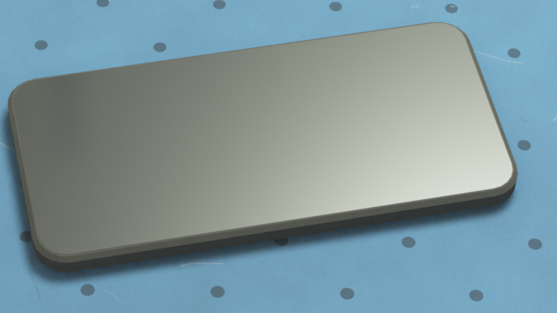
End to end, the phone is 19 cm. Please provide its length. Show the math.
Actual span = 19.0 cm (your figure)
So the length is 19.0 cm.
